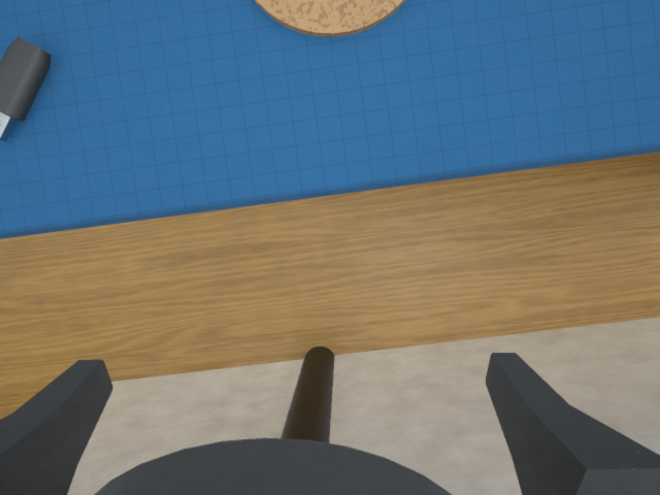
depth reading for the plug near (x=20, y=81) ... 188 mm.
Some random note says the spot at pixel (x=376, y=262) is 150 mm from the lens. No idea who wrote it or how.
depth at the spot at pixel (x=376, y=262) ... 1122 mm.
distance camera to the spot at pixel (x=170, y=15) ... 194 mm.
